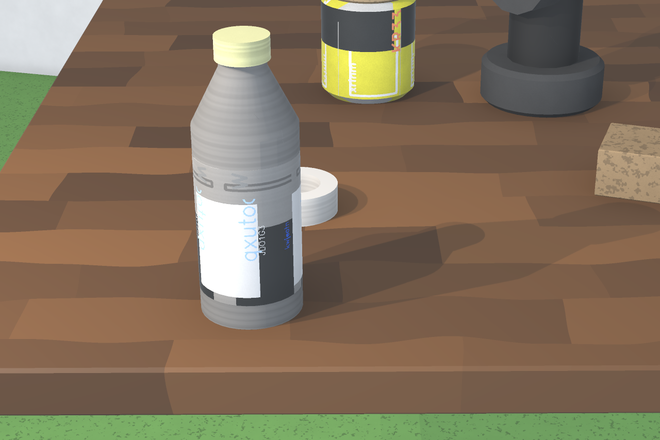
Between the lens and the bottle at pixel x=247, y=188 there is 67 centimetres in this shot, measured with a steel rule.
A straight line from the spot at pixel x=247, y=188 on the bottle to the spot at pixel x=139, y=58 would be 49.9 centimetres long.
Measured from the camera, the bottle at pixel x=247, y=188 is 67 centimetres away.
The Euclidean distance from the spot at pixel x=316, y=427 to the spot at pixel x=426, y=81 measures 108.4 centimetres.
